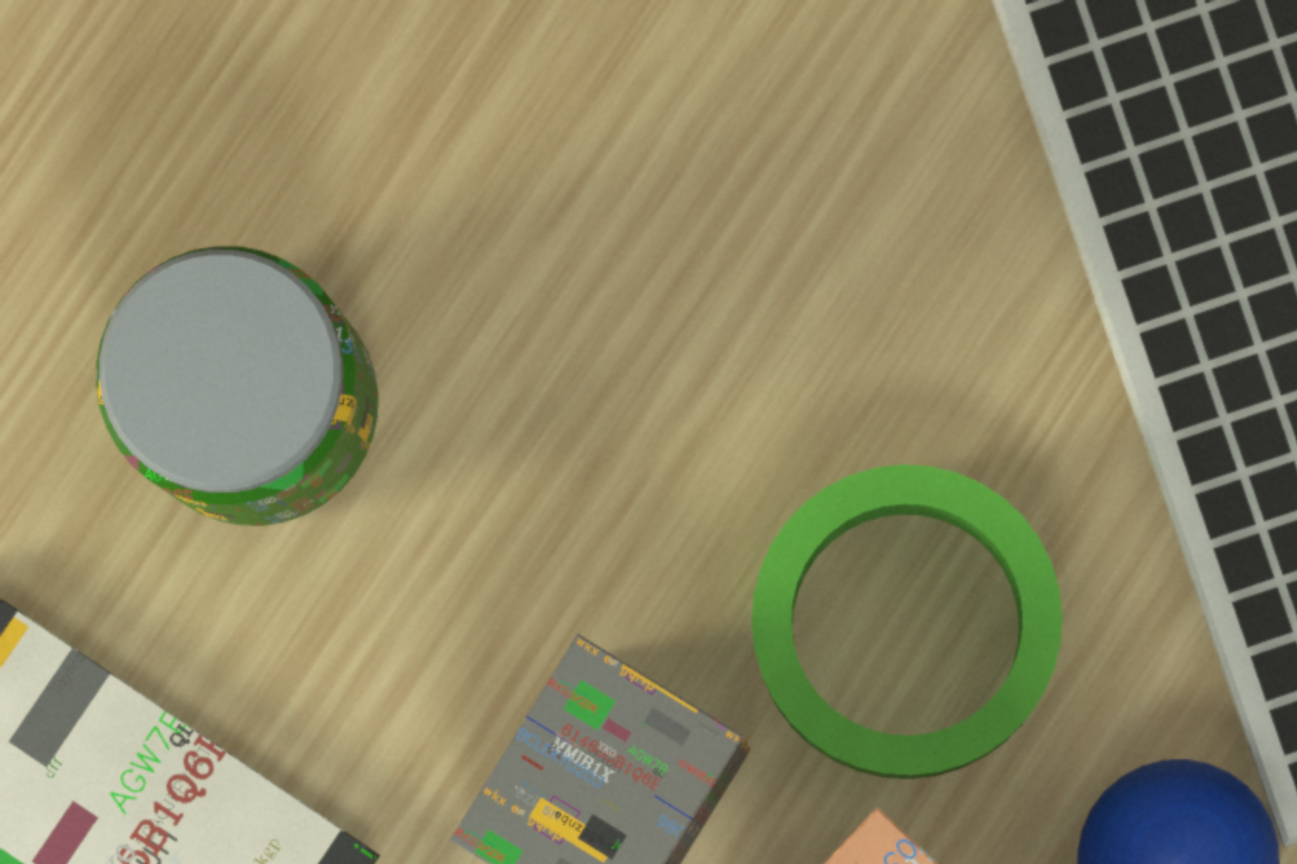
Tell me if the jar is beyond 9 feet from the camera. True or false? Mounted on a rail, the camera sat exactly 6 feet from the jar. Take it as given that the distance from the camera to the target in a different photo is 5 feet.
false

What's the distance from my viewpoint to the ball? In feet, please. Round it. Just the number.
6

